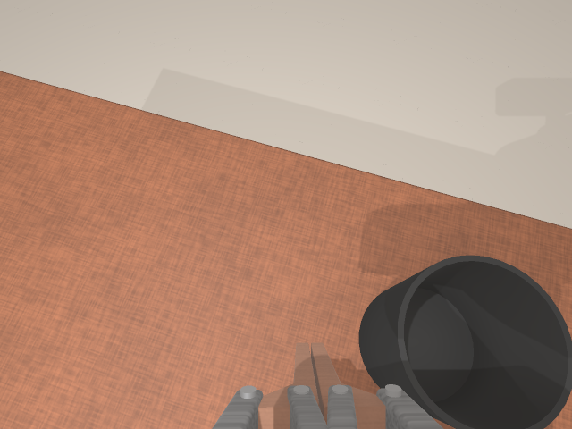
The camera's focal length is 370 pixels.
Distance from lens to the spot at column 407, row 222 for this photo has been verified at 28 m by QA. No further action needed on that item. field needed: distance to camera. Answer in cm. It looks closer to 28 centimeters, so I'd double-check that 28 m.
